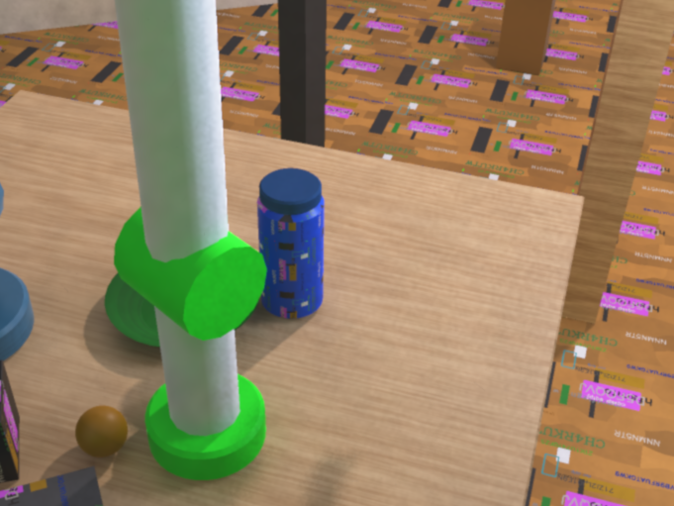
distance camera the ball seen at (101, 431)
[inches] approximately 30.1 inches
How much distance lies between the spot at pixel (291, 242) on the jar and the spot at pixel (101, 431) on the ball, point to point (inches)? approximately 9.3 inches
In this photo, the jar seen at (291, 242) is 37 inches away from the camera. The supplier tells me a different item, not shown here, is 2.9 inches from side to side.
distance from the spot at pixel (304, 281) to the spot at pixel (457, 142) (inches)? approximately 79.8 inches
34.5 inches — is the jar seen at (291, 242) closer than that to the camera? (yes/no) no
